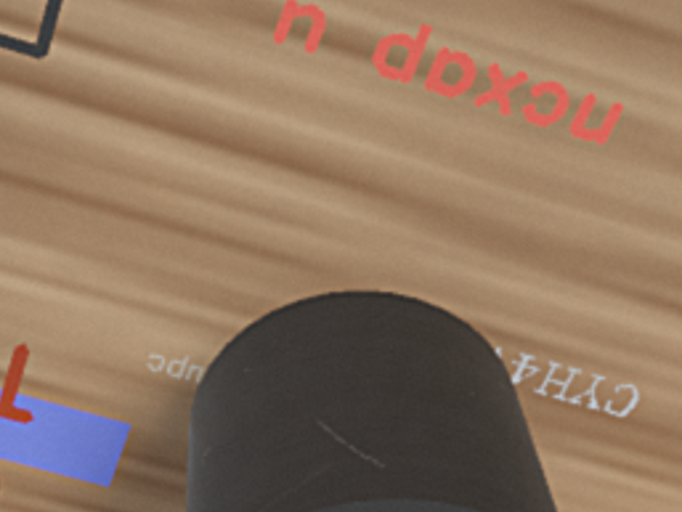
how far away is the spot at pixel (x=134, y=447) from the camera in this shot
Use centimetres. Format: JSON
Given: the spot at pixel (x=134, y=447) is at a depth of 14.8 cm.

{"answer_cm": 14.8}

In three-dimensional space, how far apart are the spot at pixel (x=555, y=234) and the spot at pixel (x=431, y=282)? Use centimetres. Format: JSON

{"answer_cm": 1.3}

